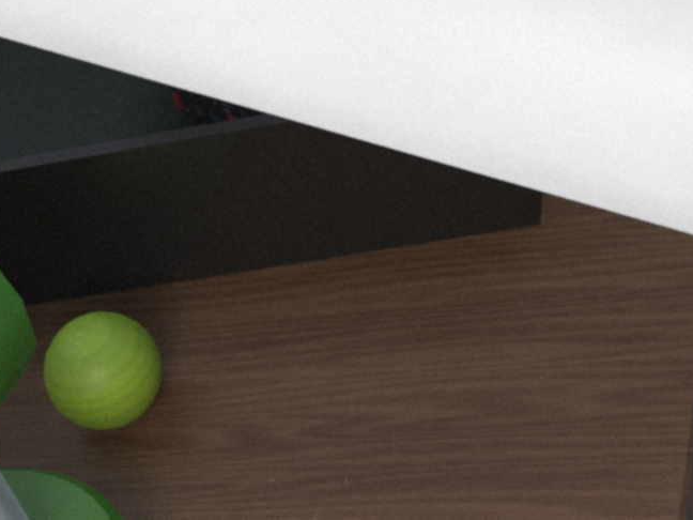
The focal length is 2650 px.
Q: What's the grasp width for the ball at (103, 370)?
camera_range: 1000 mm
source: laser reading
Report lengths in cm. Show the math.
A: Distance = 100.0 cm (your figure)
Opposite edges: (44, 371), (160, 371)
Span in pixels = 160 − 44 = 116 px
Physical span = distance × span in pixels ÷ focal length = 100.0 × 116 ÷ 2650 = 4.4 cm
